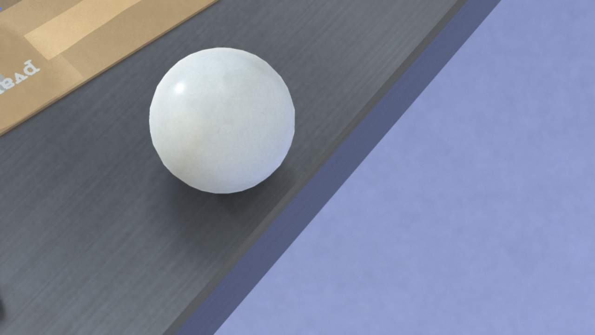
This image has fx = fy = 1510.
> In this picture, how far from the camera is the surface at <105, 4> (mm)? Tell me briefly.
The distance between the lens and the surface at <105, 4> is 496 mm.
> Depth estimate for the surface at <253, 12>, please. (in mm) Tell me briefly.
The distance from the camera to the surface at <253, 12> is 497 mm.
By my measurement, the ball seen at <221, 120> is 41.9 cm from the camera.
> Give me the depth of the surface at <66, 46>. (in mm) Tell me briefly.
The depth of the surface at <66, 46> is 482 mm.
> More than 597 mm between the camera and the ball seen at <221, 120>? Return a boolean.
false
